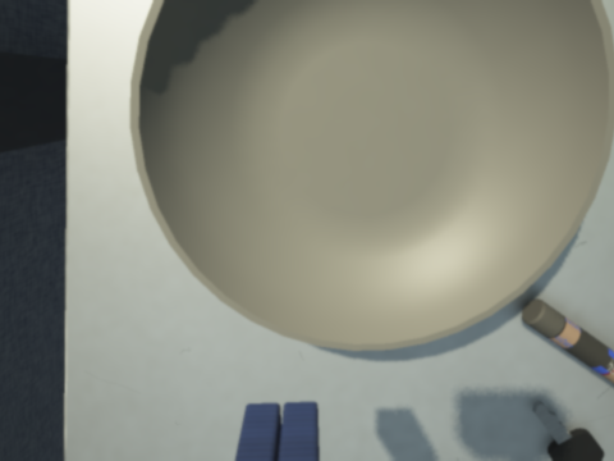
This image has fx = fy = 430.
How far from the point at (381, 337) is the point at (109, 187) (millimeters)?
132 mm
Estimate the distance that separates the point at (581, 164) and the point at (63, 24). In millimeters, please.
655 mm
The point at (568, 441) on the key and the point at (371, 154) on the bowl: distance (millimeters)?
187 mm
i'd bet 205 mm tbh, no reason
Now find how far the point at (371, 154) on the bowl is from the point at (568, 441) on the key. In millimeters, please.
187 mm
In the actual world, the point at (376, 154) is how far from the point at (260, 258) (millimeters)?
65 mm
